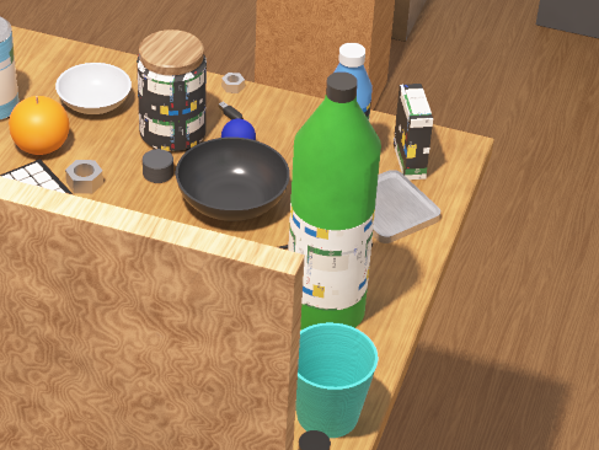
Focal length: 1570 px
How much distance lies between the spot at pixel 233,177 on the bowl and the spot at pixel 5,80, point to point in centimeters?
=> Around 30.7 cm
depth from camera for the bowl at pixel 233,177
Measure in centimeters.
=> Around 188.8 cm
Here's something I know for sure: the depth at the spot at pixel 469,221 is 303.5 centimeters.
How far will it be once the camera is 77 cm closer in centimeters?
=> 226.5 cm
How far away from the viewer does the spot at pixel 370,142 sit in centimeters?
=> Around 156 cm
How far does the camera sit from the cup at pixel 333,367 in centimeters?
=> Around 161.9 cm
